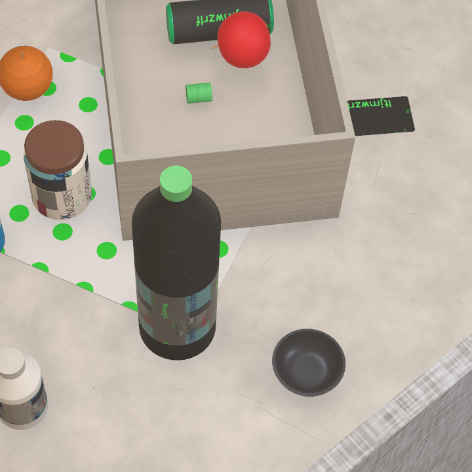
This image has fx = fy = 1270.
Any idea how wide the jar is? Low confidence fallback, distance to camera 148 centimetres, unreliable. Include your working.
Distance from the camera ~ 143.7 cm
Endpoints: (27, 173), (88, 166)
Span in pixels = sqrt((88 - 27)**2 + (173 - 166)**2) = 61 px
Actual span = distance from the camera * span in pixels / focal length = 143.7 * 61 / 1270 = 6.9 cm
